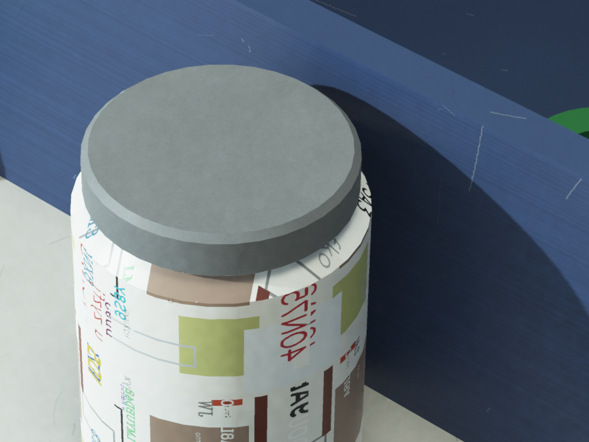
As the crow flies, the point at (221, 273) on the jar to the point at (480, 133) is 8 cm.
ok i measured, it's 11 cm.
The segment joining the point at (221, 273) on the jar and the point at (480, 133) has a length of 11 cm.
